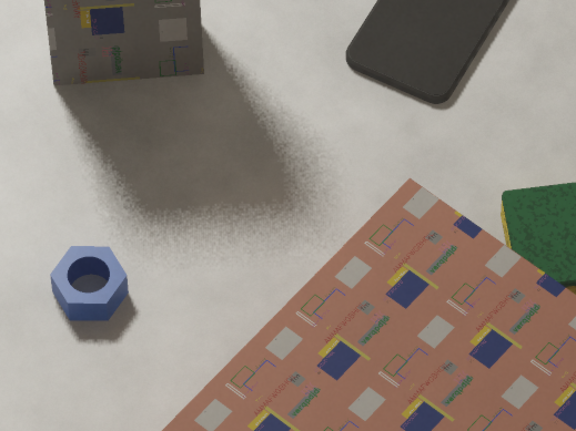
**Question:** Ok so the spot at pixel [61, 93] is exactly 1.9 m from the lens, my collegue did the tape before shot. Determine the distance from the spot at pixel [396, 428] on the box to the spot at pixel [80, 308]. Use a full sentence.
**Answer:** Measured point to point, the spot at pixel [396, 428] on the box and the spot at pixel [80, 308] are 0.17 m apart.

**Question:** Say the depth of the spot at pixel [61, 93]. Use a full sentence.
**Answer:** Along the camera's viewing axis, the spot at pixel [61, 93] is 1.9 m out.

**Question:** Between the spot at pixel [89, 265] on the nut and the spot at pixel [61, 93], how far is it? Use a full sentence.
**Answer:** Measured in 3D, the distance from the spot at pixel [89, 265] on the nut to the spot at pixel [61, 93] is 0.1 m.

